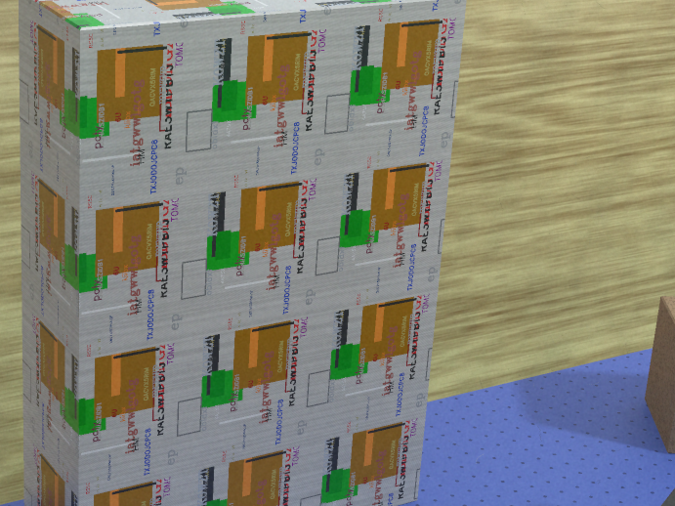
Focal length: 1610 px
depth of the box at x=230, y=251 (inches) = 24.1
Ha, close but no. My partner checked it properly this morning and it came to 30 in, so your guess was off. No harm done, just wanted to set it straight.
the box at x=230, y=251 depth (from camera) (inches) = 30
